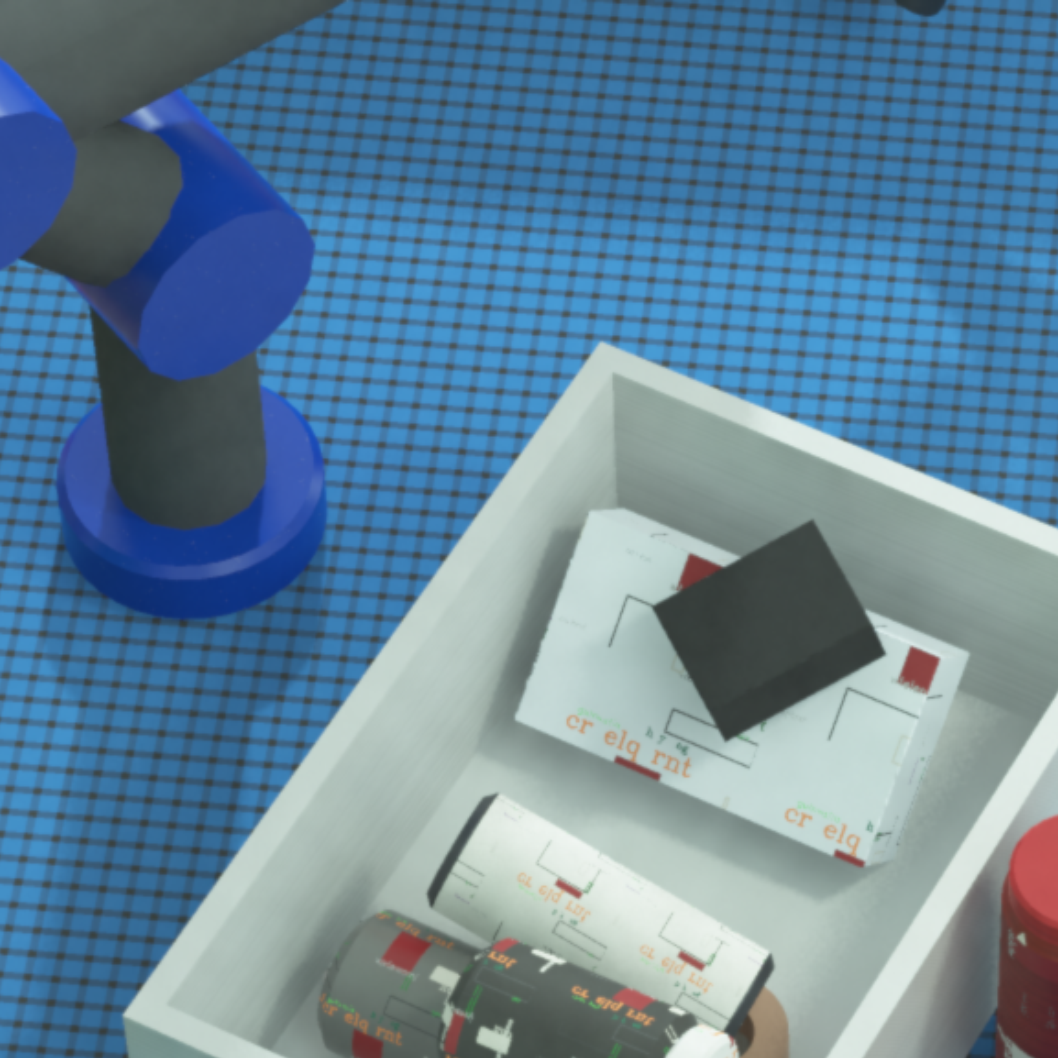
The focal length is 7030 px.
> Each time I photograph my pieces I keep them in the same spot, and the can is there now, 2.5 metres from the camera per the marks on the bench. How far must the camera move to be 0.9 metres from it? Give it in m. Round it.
1.6 metres
